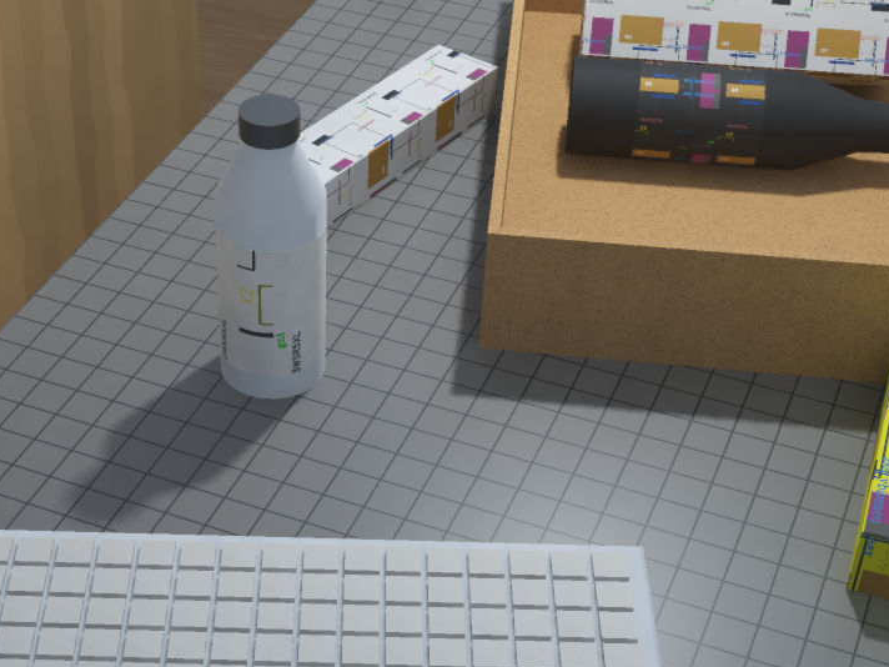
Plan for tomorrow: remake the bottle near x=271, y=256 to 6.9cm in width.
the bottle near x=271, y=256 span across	5.4cm
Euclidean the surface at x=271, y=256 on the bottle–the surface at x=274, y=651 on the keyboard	20.8cm
